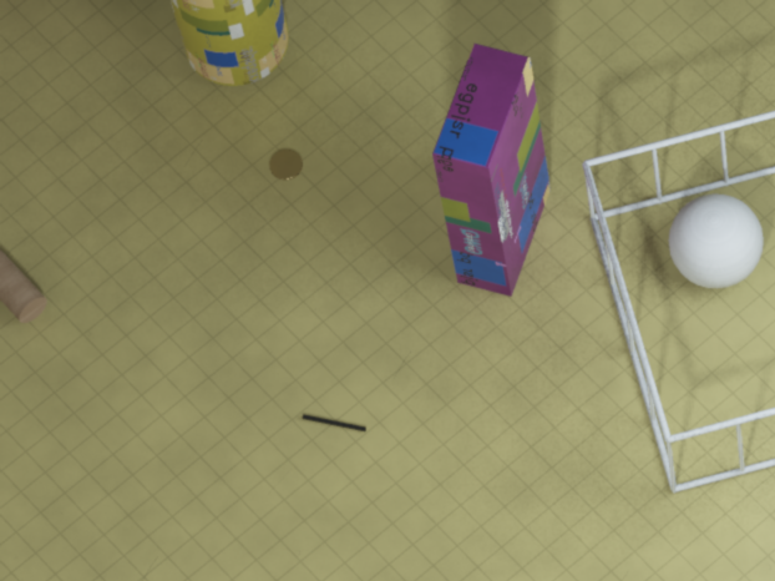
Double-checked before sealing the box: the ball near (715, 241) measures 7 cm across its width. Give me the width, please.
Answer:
7 cm
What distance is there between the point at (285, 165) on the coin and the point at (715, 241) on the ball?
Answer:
36 cm
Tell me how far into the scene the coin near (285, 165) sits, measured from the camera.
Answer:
400 cm
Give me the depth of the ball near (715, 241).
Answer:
389 cm
